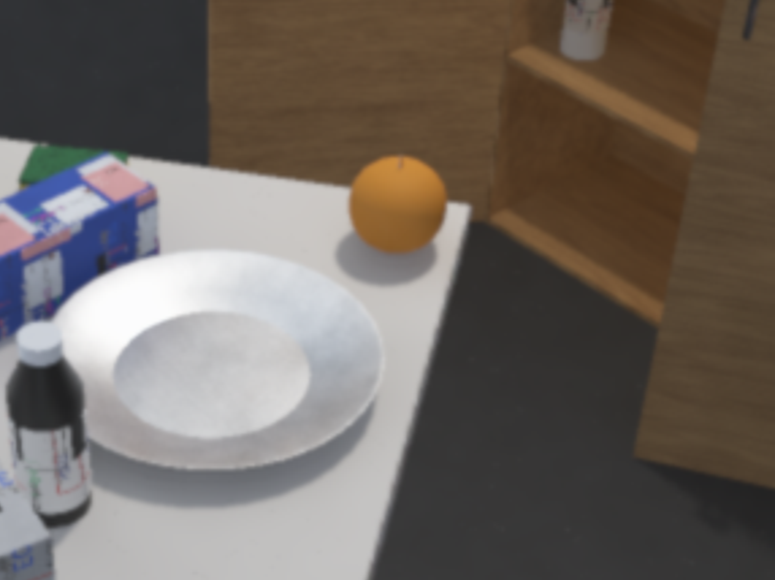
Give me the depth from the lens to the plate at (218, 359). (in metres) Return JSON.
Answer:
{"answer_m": 1.364}
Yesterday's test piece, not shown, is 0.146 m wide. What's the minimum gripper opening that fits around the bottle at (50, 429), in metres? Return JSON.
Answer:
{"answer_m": 0.051}
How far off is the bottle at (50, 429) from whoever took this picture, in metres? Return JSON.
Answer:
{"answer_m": 1.173}
